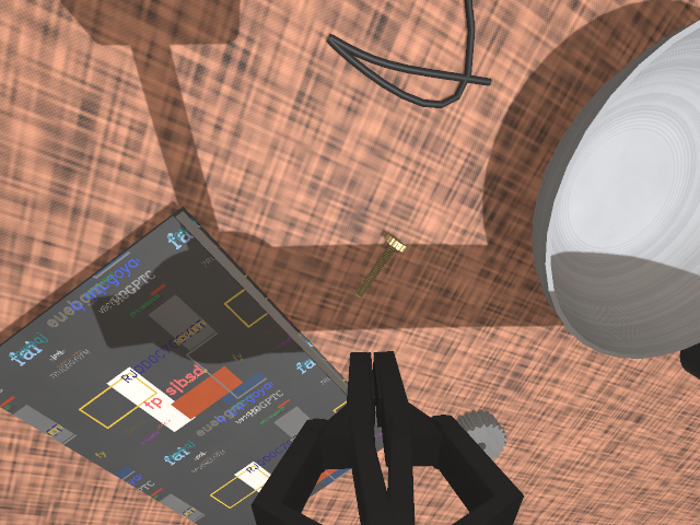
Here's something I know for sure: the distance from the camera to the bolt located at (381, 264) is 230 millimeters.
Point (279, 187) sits 210 millimeters from the camera.
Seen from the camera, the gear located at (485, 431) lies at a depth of 297 millimeters.
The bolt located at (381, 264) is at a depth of 230 millimeters.
